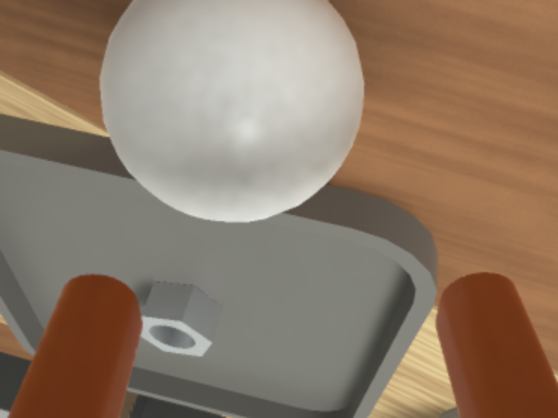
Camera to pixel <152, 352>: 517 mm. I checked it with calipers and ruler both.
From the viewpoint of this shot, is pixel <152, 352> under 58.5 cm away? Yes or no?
yes
